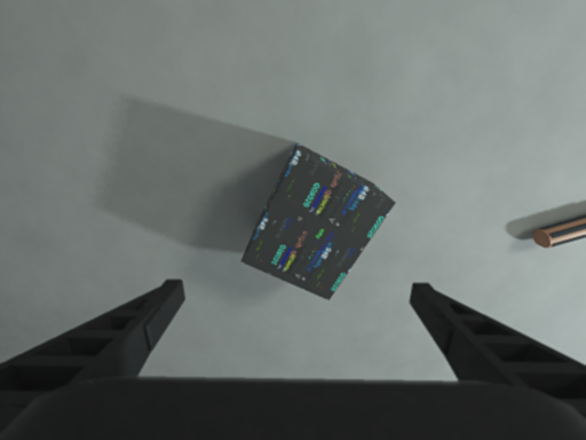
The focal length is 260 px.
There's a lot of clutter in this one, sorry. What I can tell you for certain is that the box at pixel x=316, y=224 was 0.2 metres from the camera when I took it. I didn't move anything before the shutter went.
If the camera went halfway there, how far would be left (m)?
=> 0.1
